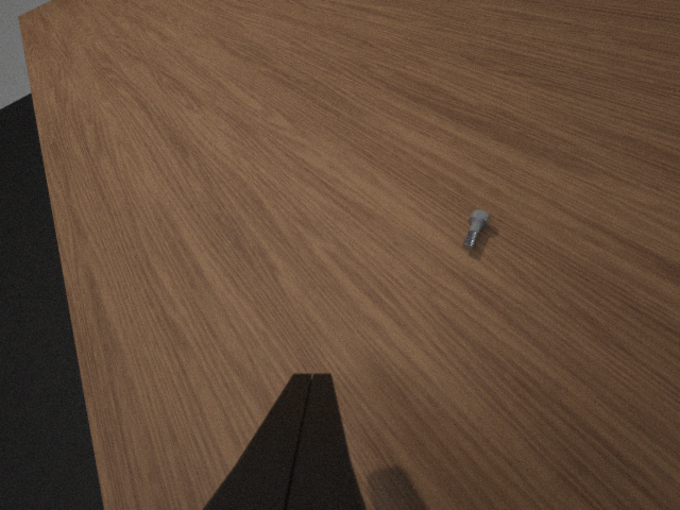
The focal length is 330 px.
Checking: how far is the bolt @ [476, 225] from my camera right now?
I'd estimate 18.8 cm.
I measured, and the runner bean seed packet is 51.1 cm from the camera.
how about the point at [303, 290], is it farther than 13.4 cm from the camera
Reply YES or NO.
YES
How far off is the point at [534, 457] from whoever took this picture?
About 13.2 cm.
